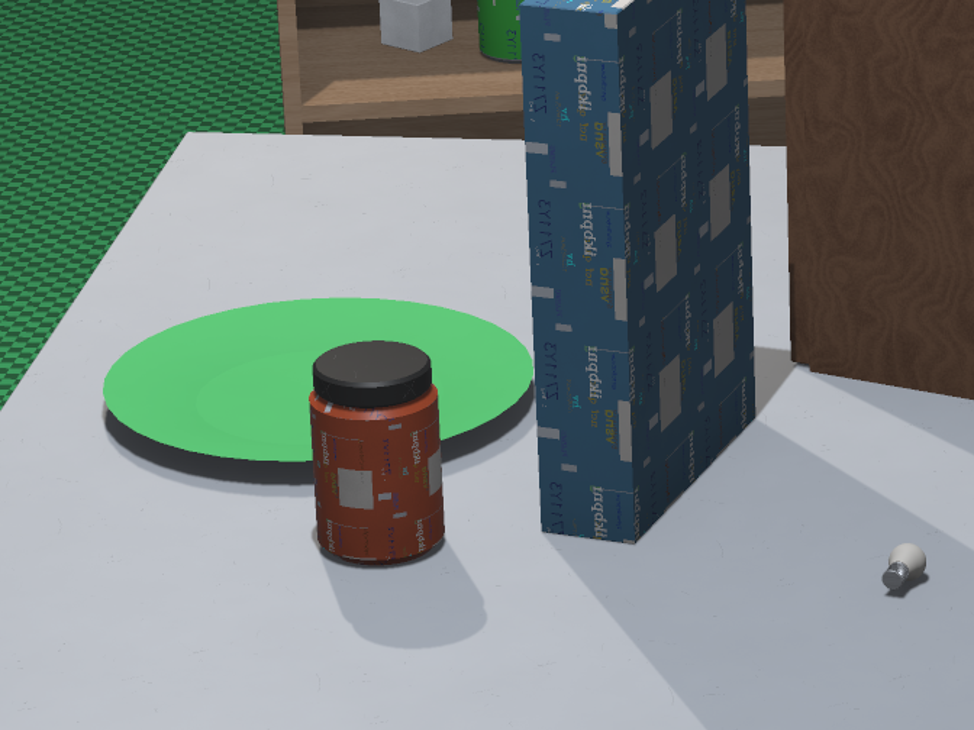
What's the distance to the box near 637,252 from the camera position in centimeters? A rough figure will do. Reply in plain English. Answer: Looks like 293 centimeters.
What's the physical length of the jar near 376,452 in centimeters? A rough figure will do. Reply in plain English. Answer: 12 centimeters.
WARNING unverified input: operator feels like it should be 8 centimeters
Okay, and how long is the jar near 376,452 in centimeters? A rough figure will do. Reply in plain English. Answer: It's 12 centimeters long.
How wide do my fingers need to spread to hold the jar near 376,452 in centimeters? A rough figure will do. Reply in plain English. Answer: About 7 centimeters across.
